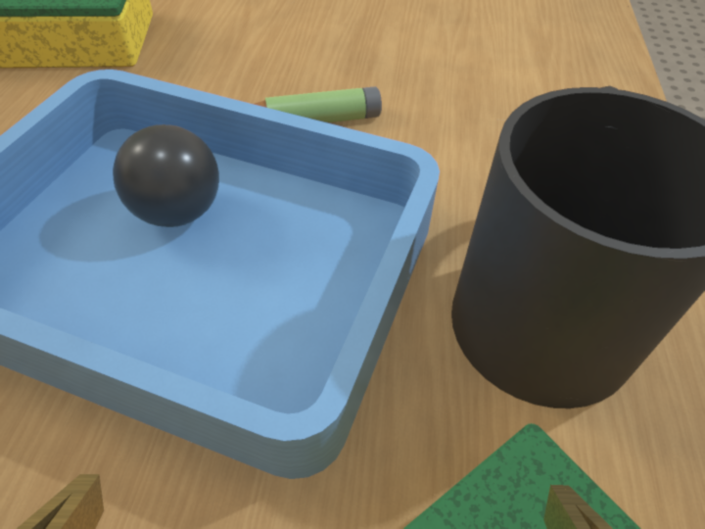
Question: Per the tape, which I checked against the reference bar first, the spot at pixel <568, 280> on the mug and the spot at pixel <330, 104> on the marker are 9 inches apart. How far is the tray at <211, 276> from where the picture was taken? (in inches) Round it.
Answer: approx. 12 inches

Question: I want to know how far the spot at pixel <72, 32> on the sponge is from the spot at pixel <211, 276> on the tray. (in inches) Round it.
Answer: approx. 9 inches

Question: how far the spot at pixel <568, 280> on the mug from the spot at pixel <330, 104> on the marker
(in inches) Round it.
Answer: 9 inches

